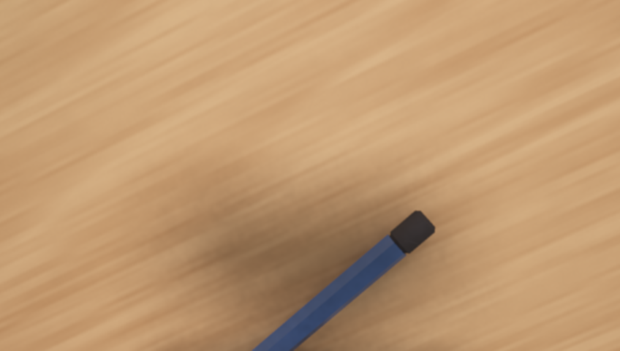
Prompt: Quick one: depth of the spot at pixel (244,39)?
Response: roughly 12.7 cm

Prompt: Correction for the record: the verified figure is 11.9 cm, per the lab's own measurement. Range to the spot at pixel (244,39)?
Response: 11.9 cm

